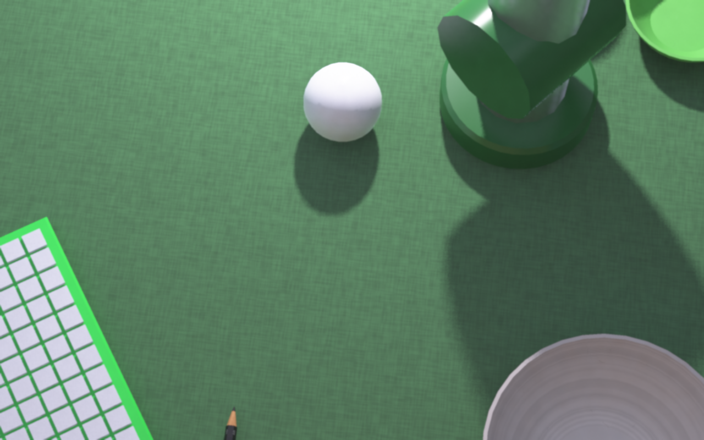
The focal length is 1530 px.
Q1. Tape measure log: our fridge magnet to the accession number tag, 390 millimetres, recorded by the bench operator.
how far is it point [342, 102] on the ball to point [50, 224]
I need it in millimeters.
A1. Around 264 millimetres, point to point.

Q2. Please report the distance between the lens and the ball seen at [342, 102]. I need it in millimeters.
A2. The camera is 1261 millimetres from the ball seen at [342, 102].

